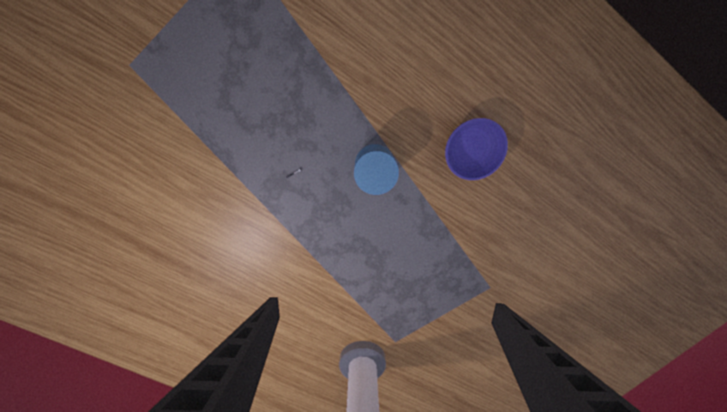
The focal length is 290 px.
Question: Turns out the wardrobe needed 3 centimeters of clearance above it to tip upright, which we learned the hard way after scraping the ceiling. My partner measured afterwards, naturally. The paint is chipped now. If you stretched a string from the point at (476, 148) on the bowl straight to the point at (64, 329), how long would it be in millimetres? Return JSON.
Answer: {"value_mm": 793}

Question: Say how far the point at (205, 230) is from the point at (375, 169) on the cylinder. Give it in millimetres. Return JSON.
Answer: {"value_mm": 299}

